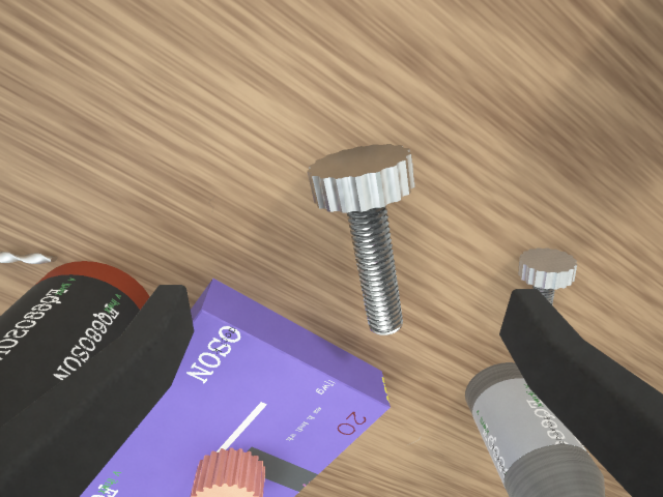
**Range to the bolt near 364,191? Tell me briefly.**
About 169 millimeters from the camera.

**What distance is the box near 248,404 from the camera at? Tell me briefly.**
Approximately 240 millimeters.

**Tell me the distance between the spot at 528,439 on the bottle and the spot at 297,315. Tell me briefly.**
Approximately 150 millimeters.

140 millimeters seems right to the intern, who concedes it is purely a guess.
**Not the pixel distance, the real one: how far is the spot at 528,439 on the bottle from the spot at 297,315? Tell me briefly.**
I get 150 millimeters.

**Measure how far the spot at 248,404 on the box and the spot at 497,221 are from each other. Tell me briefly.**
About 179 millimeters, straight-line.

